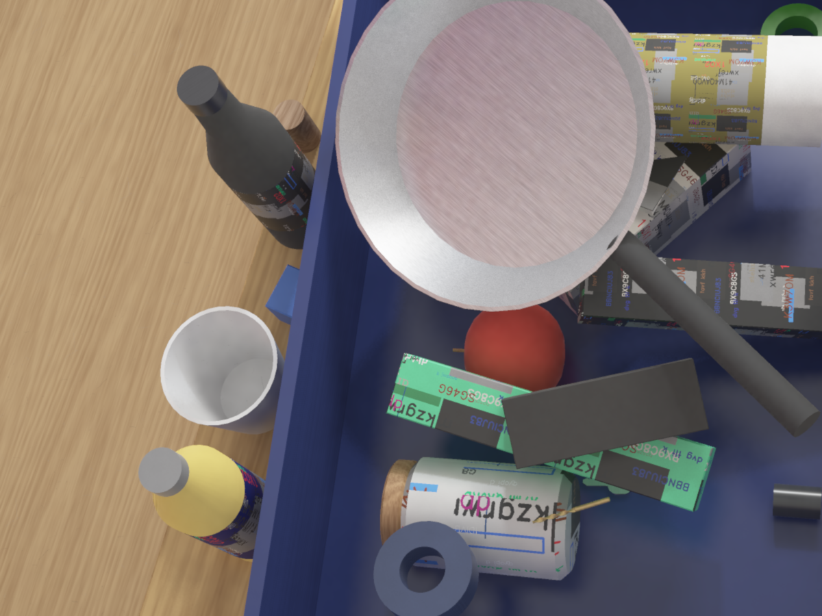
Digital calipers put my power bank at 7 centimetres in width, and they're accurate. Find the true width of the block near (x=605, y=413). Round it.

It measures about 5 centimetres.

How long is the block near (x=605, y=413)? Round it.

Somewhere around 13 centimetres.

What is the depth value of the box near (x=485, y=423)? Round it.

Estimated at 97 centimetres.

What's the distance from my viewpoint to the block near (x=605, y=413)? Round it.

It's about 93 centimetres away.

